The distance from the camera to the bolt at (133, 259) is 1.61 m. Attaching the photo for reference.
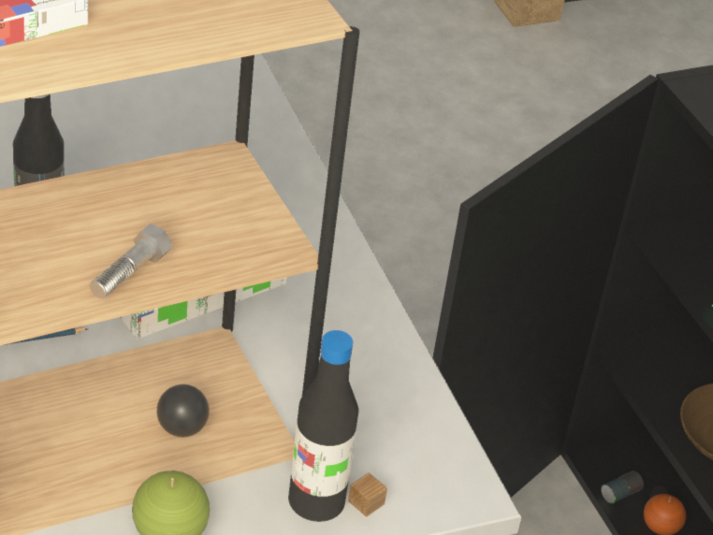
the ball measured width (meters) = 0.06
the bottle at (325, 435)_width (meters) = 0.06
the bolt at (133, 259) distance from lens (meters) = 1.61
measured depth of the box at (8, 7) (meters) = 1.44
